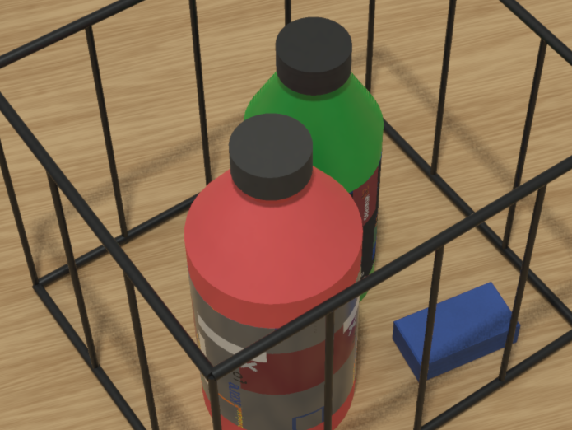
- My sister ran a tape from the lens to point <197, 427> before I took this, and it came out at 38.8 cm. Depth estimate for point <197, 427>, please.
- 38.8 cm.
